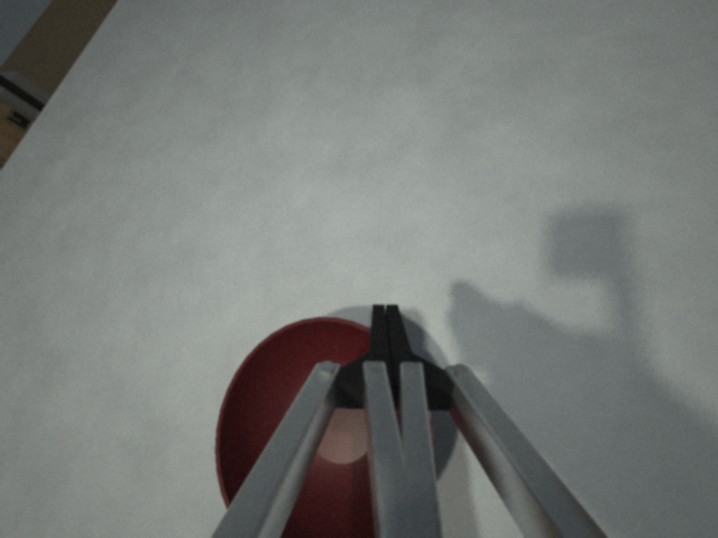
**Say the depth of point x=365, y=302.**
26 cm

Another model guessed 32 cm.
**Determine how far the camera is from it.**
26 cm

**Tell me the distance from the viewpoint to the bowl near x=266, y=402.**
23 cm

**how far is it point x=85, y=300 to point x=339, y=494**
35 cm

